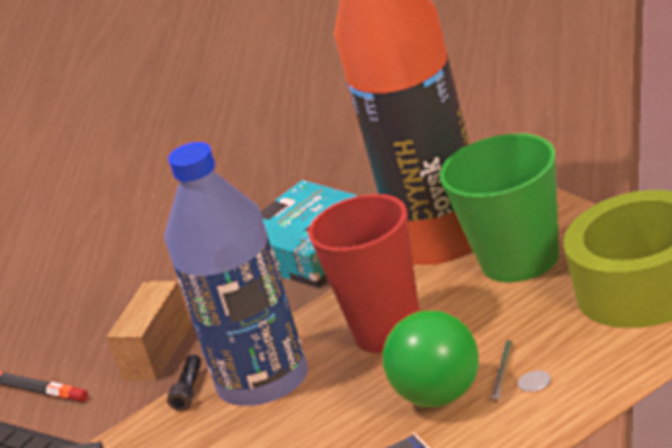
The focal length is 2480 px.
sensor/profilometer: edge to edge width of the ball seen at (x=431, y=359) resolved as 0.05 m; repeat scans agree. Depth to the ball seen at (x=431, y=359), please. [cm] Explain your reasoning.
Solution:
Real span = 5.0 cm (as stated)
Endpoints: (384, 358), (478, 358)
Apparent span = 478 - 384 = 94 px
Distance from the camera = focal length · real span / apparent span = 2480 · 5.0 / 94 = 131.9 cm
